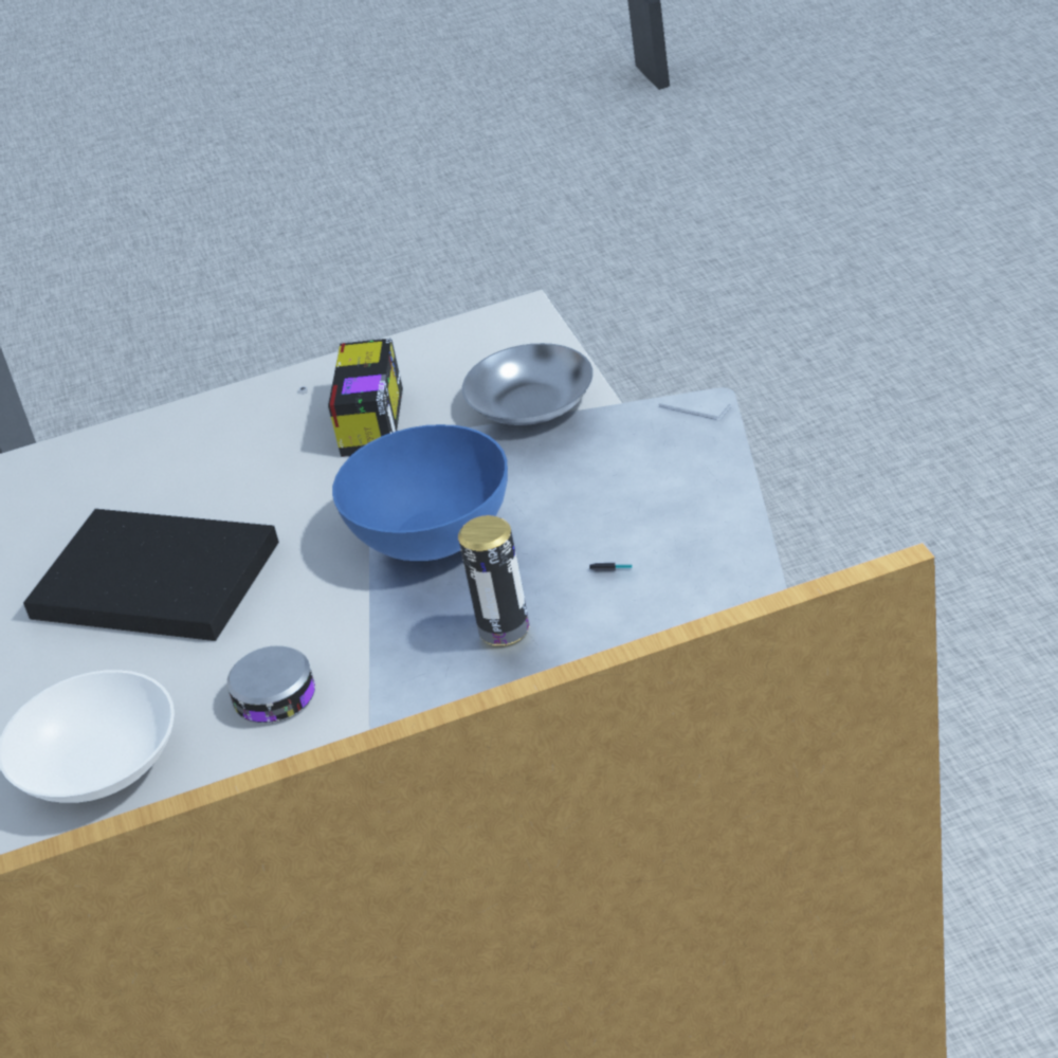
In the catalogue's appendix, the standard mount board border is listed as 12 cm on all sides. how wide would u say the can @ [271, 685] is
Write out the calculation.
Depth ≈ 195.8 cm
Opposite edges: (230, 698), (311, 671)
Size in the image = sqrt((311 - 230)^2 + (698 - 671)^2) = 85 px
Focal length ≈ 1970 px
Physical size = depth * size in the image / focal length = 195.8 * 85 / 1970 = 8.4 cm
